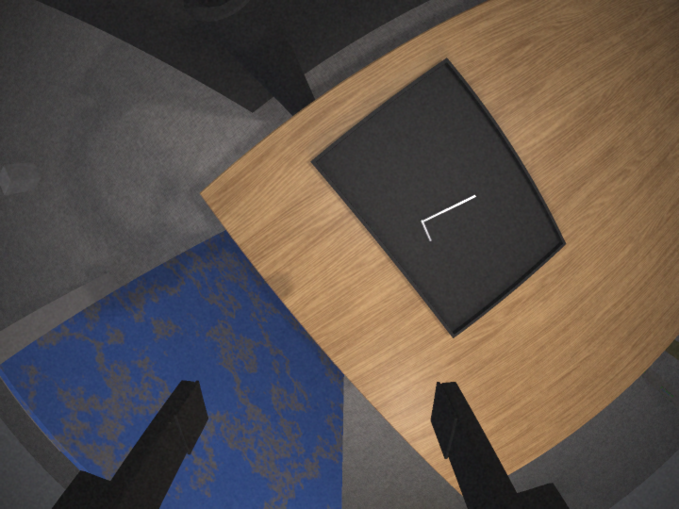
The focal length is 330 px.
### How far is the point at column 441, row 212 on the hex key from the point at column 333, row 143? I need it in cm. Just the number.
13.1

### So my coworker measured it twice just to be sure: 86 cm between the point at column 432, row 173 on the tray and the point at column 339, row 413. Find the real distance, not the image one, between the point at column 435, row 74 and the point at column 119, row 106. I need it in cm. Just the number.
149.1

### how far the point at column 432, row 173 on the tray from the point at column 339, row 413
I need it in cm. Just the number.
86

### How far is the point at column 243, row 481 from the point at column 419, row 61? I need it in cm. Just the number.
66.9

